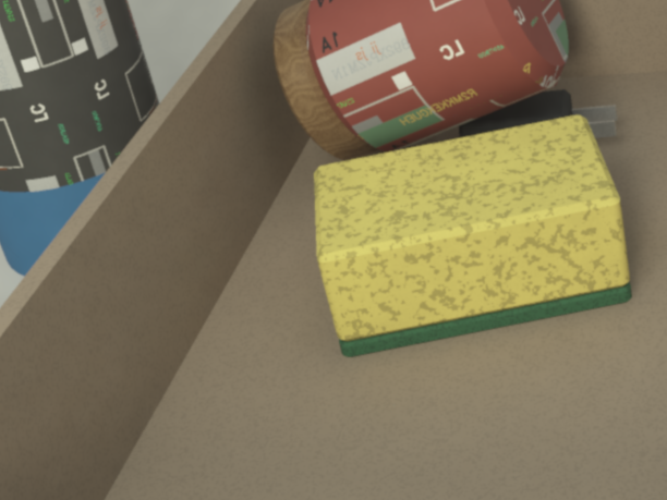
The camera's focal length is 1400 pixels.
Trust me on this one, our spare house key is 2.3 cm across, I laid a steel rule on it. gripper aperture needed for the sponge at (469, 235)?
Roughly 9.6 cm.

